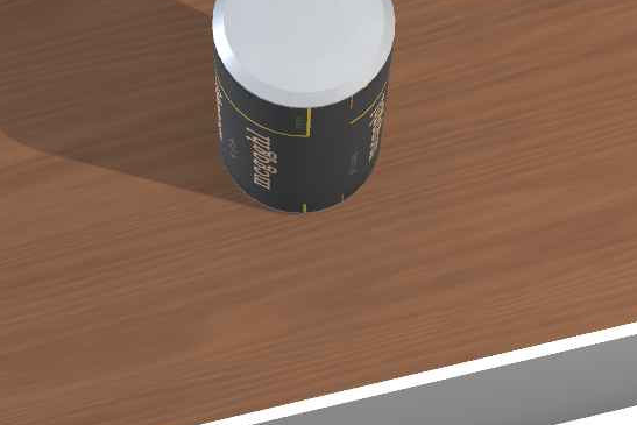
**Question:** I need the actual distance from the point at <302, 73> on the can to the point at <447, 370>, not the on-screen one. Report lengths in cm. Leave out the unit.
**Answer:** 11.9

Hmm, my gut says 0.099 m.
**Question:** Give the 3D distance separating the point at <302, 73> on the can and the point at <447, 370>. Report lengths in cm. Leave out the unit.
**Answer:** 11.9

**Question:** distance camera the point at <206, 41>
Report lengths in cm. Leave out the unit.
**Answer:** 90.2

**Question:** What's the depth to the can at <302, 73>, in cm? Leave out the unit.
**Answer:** 76.6

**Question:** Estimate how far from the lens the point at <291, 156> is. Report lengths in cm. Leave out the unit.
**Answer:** 81.3

